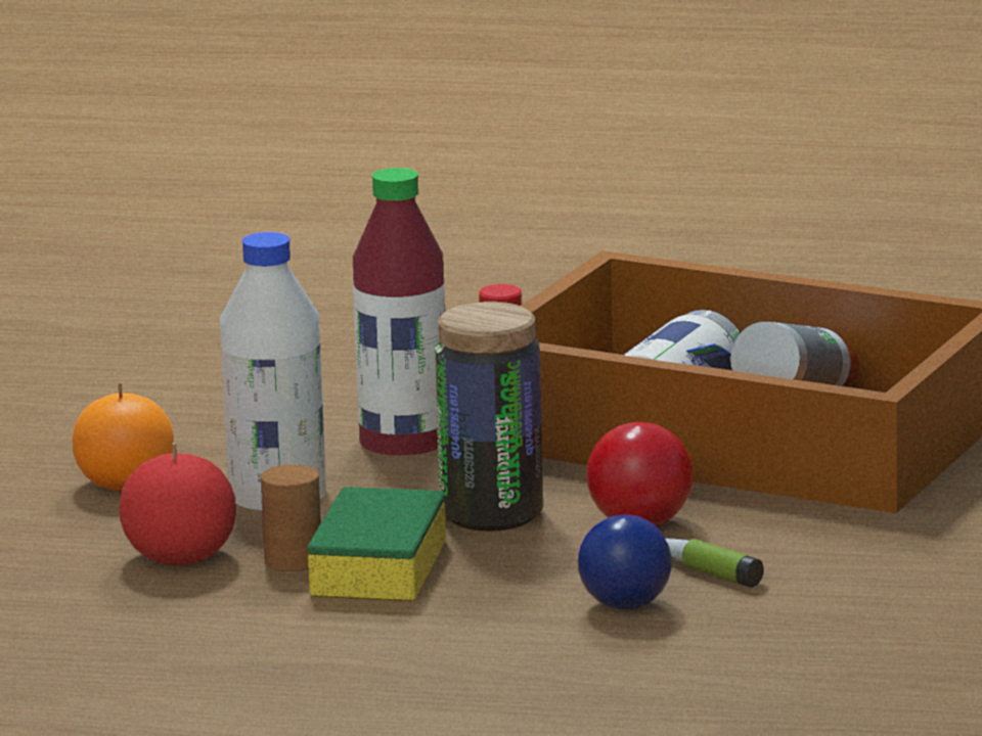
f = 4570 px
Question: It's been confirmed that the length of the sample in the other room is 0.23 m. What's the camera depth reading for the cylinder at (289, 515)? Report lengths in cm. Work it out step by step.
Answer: Physical size: about 3.6 cm
Endpoints: (262, 519), (320, 516)
Size in pixels = sqrt((320 - 262)^2 + (519 - 516)^2) = 58 px
Distance from the camera = focal length * physical size / size in pixels = 4570 * 3.6 / 58 = 283.7 cm
